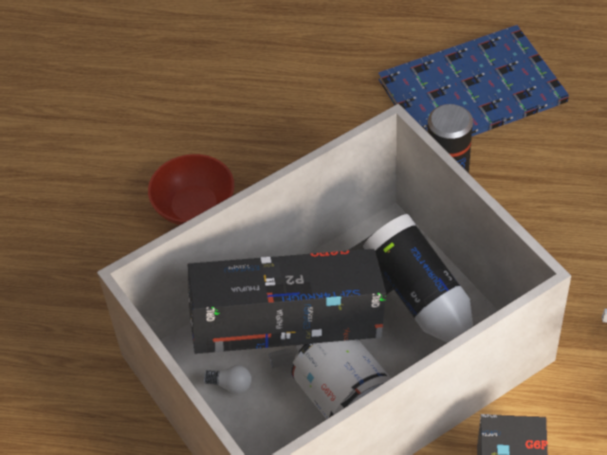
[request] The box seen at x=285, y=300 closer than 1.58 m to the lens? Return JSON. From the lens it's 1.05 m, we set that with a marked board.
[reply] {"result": true}
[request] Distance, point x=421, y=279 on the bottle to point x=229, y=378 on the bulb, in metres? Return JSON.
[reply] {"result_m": 0.18}
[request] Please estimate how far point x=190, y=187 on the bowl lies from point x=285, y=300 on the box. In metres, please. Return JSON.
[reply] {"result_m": 0.26}
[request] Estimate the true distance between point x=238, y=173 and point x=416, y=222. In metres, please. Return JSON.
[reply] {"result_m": 0.18}
